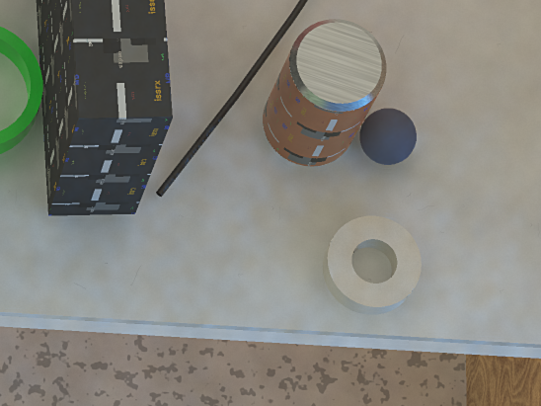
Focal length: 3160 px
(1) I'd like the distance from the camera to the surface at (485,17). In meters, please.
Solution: Maybe 2.28 m.
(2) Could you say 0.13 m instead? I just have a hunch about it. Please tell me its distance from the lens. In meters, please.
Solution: I'd estimate 2.28 m.
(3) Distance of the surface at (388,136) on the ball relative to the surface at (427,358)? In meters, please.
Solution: approx 1 m
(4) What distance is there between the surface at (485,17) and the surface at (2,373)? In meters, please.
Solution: That's roughly 0.96 m.
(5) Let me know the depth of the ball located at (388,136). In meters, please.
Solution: 2.2 m or so.
